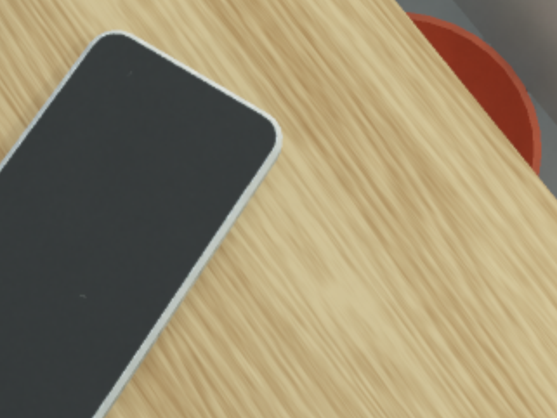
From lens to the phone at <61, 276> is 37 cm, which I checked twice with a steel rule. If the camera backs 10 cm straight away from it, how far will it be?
47 cm
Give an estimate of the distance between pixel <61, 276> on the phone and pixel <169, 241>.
approx. 3 cm
